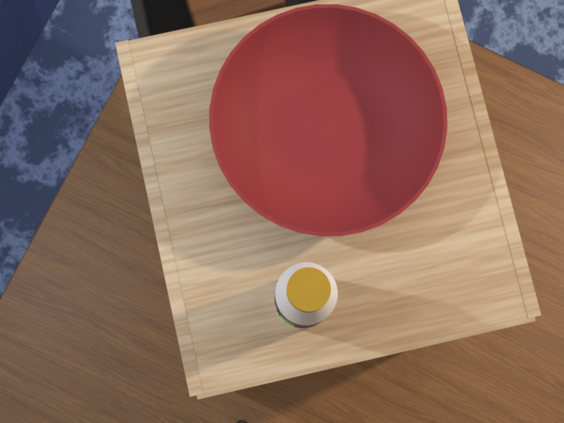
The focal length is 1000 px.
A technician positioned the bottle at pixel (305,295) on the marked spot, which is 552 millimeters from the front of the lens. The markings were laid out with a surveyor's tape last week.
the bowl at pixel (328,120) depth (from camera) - 668 millimeters
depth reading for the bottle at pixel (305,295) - 552 millimeters
